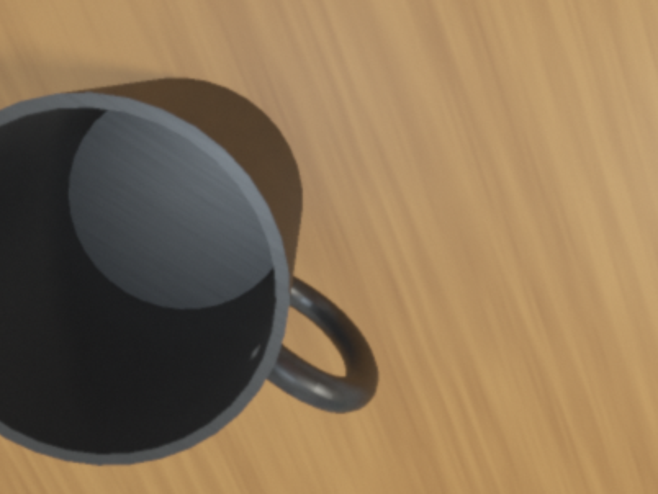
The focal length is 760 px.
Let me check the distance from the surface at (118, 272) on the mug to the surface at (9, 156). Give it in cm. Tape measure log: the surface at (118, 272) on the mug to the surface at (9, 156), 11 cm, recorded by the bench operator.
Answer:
11
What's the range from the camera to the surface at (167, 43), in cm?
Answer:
33
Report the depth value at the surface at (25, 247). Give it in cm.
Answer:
29
